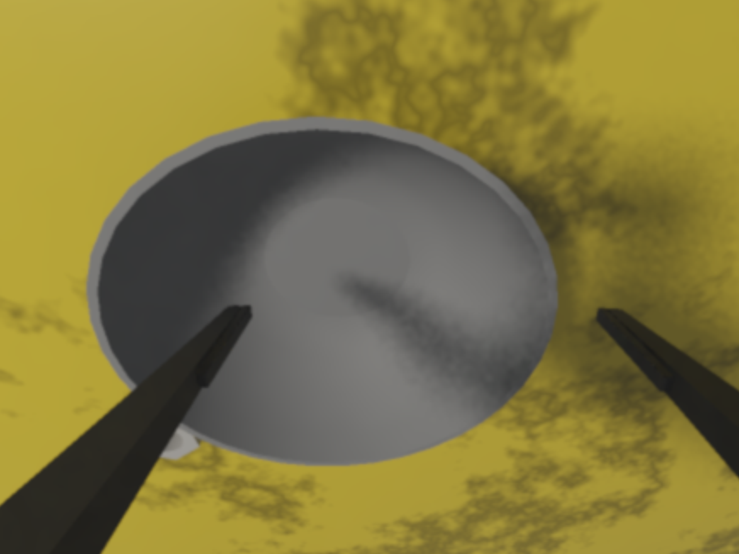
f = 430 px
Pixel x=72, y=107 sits 15 centimetres from the camera.
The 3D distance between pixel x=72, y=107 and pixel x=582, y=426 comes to 30 centimetres.
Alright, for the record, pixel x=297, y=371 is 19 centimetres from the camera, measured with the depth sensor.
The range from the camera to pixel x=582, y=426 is 25 centimetres.
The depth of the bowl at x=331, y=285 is 18 centimetres.
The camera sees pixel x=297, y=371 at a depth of 19 centimetres.
